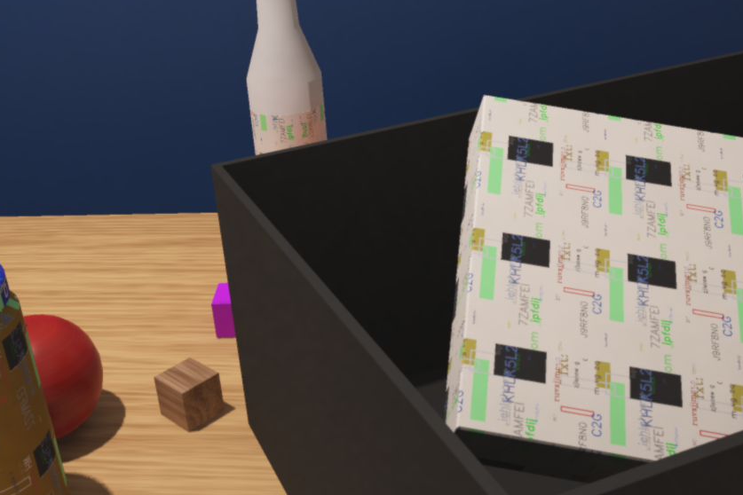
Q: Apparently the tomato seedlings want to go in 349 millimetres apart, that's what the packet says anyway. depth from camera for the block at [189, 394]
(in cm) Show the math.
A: Actual span ≈ 4.3 cm
Opposite edges: (160, 410), (219, 378)
Span in pixels = √((219 - 160)² + (410 - 378)²) = 67 px
Focal length ≈ 940 px
Distance = focal length · actual span / span in pixels = 940 · 4.3 / 67 = 60.3 cm
